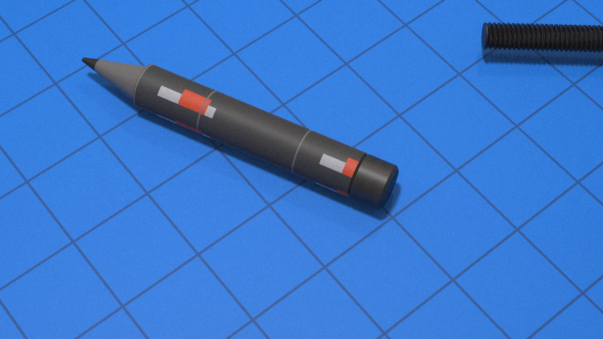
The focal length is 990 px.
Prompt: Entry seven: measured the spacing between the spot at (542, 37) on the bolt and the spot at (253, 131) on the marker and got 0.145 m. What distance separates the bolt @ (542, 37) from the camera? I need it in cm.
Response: 46.6 cm

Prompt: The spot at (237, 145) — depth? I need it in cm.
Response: 43.9 cm

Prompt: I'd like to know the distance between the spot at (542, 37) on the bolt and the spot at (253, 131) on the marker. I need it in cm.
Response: 14.5 cm

